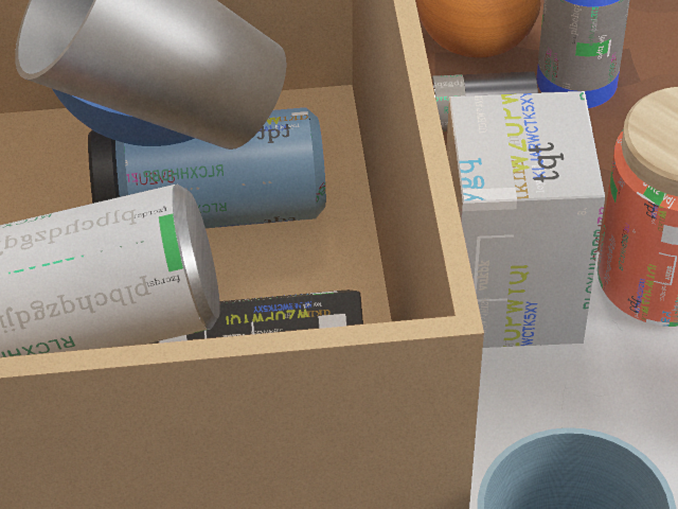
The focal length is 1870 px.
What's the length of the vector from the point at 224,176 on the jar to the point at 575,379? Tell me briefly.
Roughly 22 centimetres in a straight line.
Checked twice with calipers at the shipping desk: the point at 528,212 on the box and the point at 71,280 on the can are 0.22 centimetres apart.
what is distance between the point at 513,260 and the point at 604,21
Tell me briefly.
Close to 19.7 centimetres.
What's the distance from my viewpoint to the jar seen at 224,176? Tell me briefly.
The camera is 102.2 centimetres from the jar seen at 224,176.
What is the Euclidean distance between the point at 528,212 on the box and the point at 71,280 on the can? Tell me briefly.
Roughly 24.7 centimetres. The 0.22 centimetres figure must have the wrong number or unit.
